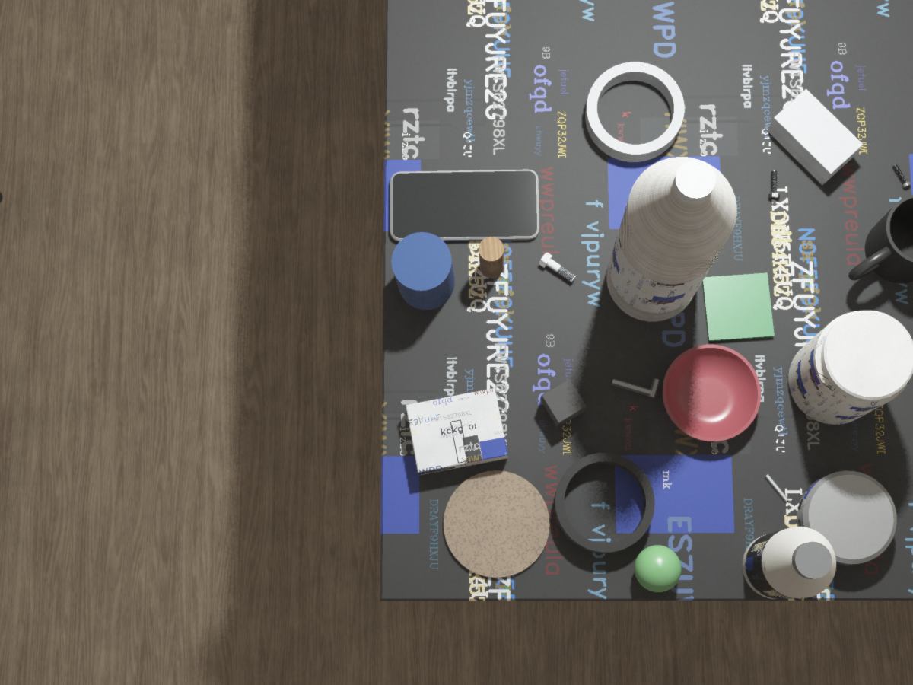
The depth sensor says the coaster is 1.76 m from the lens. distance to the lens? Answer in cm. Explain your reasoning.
Distance from the camera ≈ 176.0 cm (as stated)
Answer: 176.0 cm
